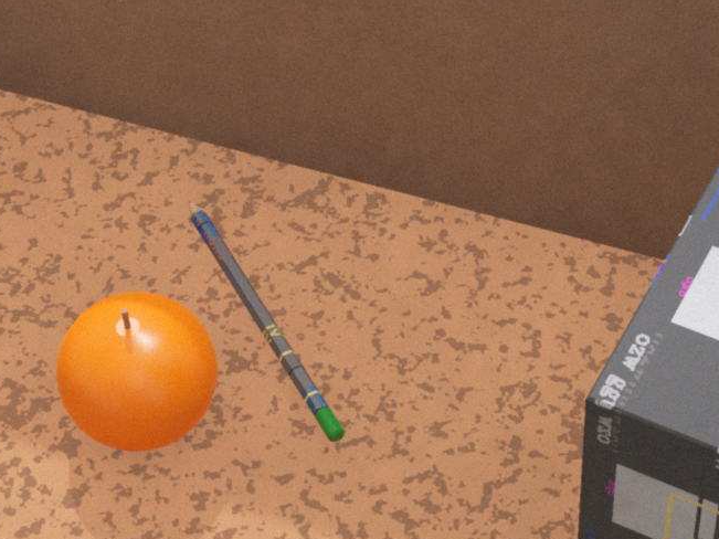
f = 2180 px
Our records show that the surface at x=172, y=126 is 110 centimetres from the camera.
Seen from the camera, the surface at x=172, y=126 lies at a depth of 110 centimetres.
